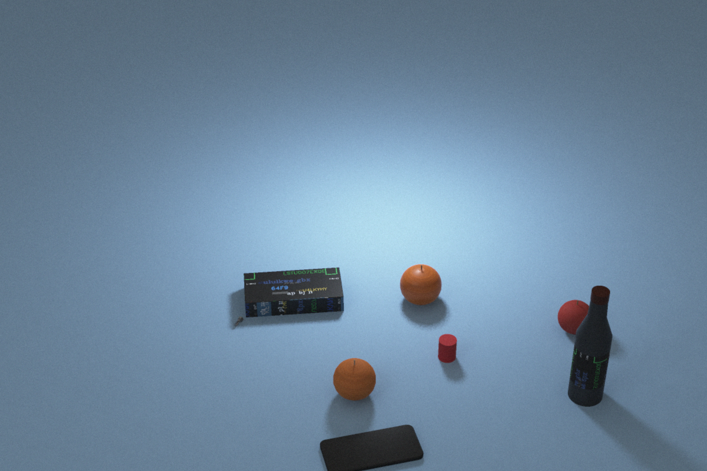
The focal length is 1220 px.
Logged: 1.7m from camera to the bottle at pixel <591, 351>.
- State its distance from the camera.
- 1.7m
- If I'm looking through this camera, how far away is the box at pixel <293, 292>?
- 1.93m
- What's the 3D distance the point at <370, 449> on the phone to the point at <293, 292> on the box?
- 0.34m
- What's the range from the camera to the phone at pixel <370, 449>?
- 1.68m
